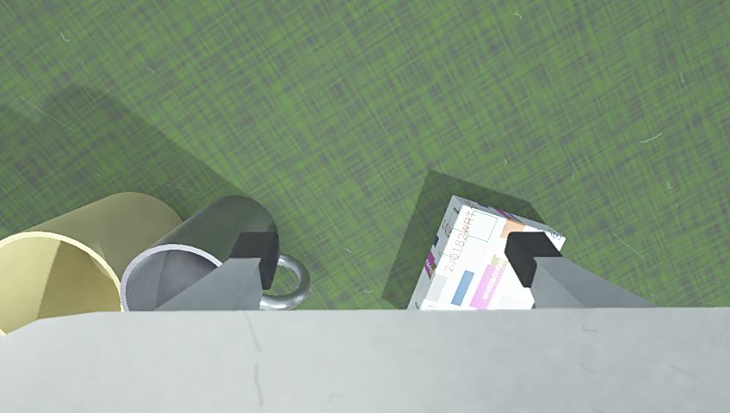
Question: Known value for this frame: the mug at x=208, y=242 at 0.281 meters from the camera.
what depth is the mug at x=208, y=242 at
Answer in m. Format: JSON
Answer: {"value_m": 0.281}

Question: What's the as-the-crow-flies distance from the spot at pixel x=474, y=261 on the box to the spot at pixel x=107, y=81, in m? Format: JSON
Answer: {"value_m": 0.389}

